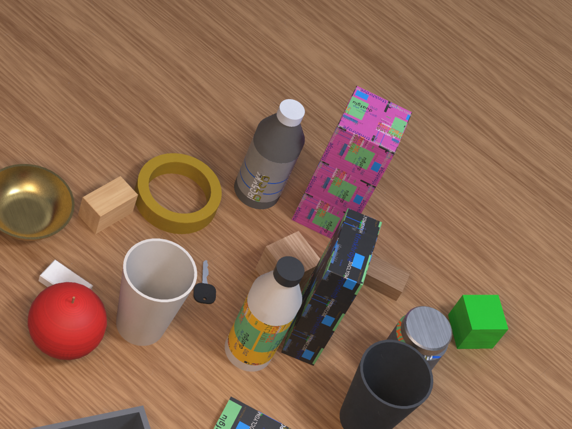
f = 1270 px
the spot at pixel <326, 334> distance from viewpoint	5 feet
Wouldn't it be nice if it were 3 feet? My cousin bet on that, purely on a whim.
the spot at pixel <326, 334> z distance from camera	5 feet
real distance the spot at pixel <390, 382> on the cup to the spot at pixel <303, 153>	1 foot
